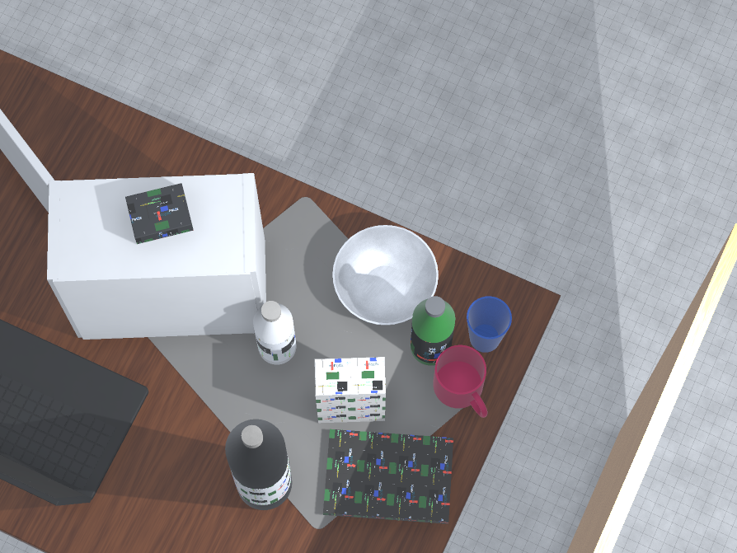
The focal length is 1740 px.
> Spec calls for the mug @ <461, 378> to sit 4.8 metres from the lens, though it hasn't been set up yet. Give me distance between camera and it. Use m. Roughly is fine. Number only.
2.8
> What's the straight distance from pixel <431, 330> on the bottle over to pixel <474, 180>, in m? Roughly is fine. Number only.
1
